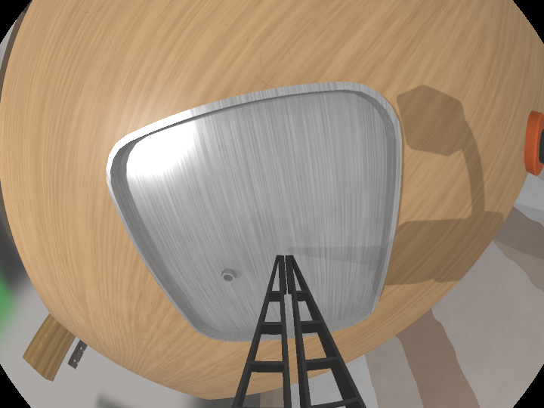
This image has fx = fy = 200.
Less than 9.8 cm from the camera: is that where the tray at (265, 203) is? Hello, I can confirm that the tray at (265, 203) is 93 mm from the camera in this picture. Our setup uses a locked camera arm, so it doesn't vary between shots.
Yes
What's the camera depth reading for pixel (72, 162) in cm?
8.2 cm
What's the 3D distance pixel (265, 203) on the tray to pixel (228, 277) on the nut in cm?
5.4 cm
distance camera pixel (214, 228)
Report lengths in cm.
9.9 cm
